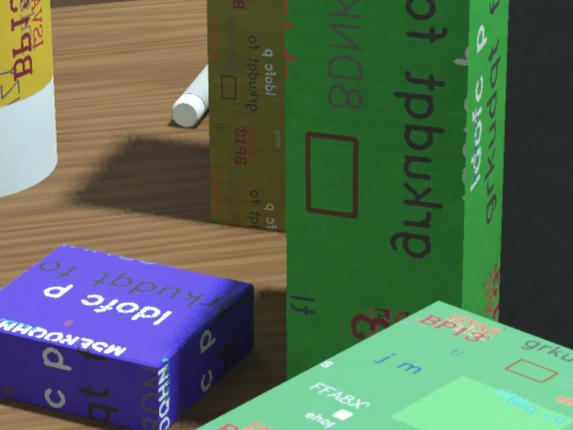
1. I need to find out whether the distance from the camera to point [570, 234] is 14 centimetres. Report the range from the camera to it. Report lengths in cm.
66.4 cm
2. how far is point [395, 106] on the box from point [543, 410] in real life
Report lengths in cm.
36.6 cm
